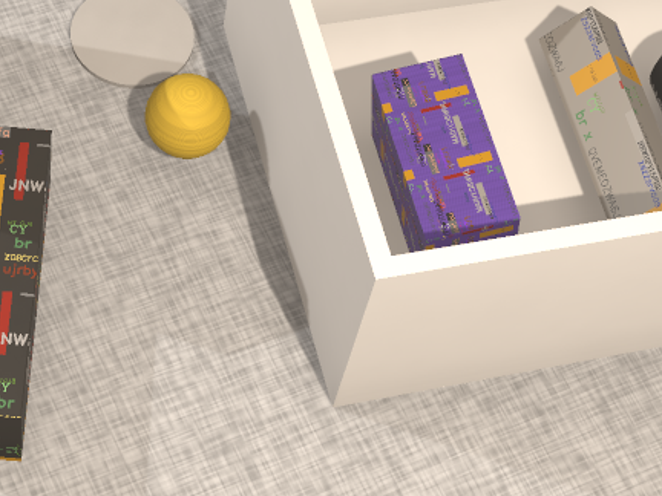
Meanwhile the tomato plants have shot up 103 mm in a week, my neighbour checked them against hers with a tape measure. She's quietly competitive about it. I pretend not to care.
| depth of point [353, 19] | 1349 mm |
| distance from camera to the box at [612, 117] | 1284 mm |
